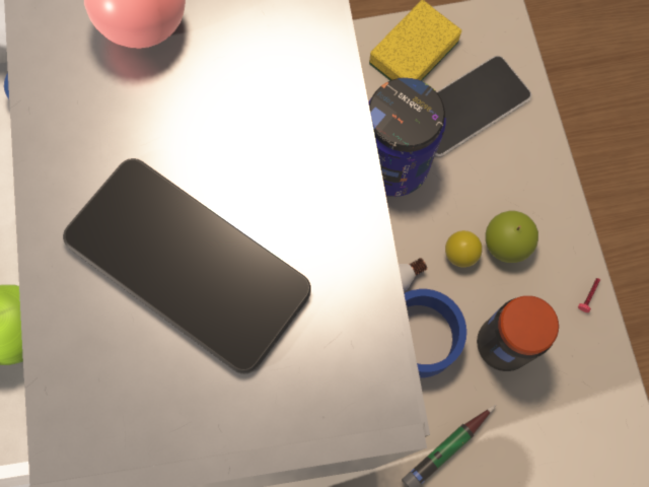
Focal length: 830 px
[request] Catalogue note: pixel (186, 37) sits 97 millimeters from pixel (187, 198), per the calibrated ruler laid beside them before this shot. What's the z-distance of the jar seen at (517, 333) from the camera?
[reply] 657 millimeters
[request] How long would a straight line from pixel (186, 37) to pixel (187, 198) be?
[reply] 97 millimeters
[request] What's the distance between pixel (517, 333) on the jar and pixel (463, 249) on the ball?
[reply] 109 millimeters
